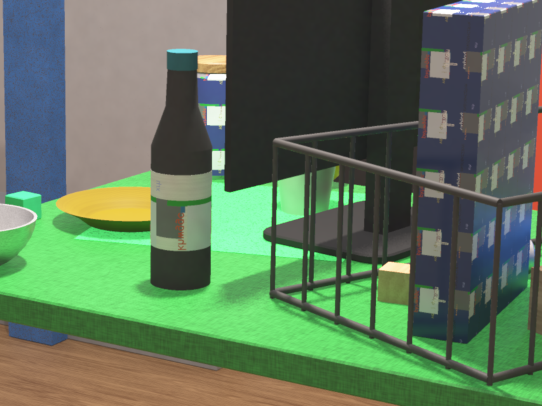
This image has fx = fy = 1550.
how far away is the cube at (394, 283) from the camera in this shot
The cube at (394, 283) sits about 148 centimeters away.
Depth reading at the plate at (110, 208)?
182 centimeters or so.
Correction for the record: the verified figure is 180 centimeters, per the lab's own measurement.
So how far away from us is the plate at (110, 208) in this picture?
The camera is 180 centimeters from the plate at (110, 208).
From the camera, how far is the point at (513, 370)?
127 centimeters.
